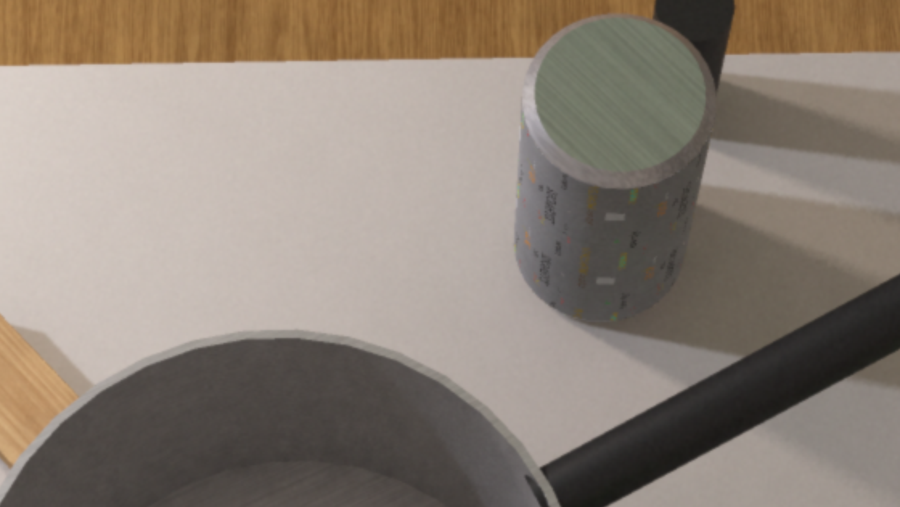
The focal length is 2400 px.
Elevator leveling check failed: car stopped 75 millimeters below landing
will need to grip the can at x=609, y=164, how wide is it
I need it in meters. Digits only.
0.063
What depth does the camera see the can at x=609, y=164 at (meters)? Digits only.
0.803
